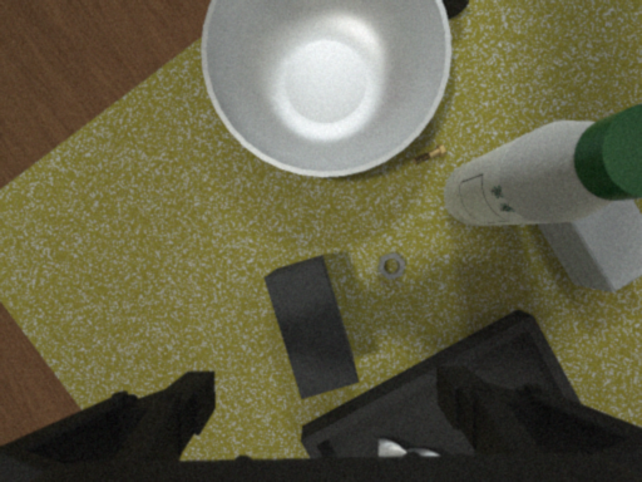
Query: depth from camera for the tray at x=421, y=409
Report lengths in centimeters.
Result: I'd say 24.3 cm.
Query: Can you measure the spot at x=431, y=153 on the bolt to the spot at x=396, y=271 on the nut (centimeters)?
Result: Close to 8.2 cm.
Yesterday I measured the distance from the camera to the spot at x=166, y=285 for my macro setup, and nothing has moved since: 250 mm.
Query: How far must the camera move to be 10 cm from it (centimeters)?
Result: That would be 15 cm.
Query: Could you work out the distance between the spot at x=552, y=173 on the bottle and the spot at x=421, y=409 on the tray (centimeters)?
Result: It comes to 18.1 cm.
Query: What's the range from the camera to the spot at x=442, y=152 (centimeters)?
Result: The camera is 23.7 cm from the spot at x=442, y=152.
